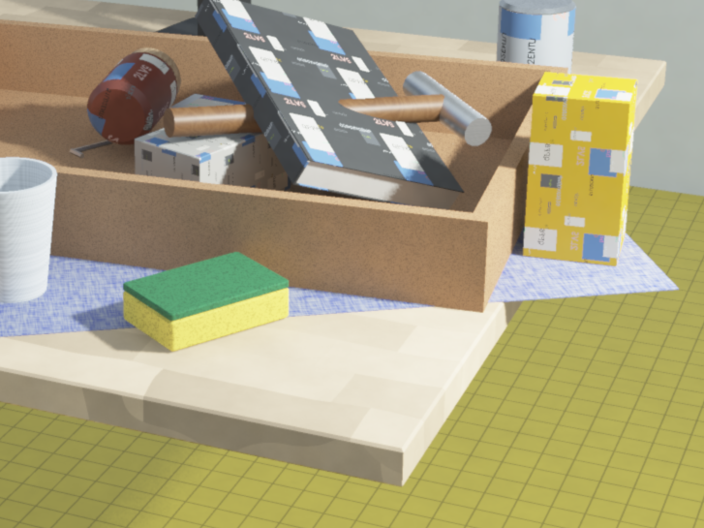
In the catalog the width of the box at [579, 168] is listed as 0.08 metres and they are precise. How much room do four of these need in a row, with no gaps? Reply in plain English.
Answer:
That would be 0.32 metres.
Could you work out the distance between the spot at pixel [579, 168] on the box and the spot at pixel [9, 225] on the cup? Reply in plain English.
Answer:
I get 0.47 metres.
